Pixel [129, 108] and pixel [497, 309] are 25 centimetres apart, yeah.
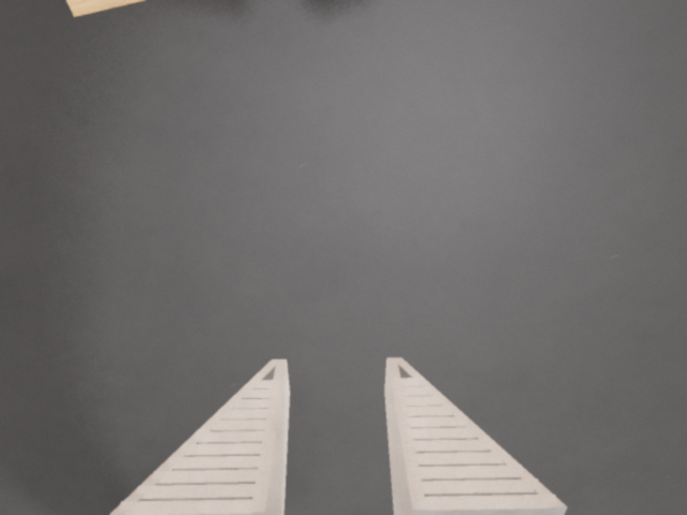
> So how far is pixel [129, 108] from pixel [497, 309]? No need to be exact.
25 centimetres
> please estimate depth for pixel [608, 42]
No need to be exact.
25 centimetres
